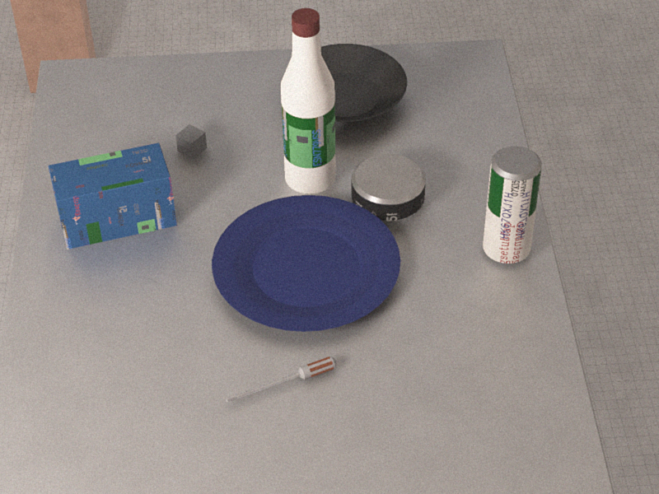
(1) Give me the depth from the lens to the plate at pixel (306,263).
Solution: 4.9 ft.
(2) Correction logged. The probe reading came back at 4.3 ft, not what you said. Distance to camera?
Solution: 4.3 ft.
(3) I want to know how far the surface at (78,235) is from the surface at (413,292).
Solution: 1.1 ft.
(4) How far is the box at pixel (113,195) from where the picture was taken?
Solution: 4.3 ft.
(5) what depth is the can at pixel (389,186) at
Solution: 4.4 ft.
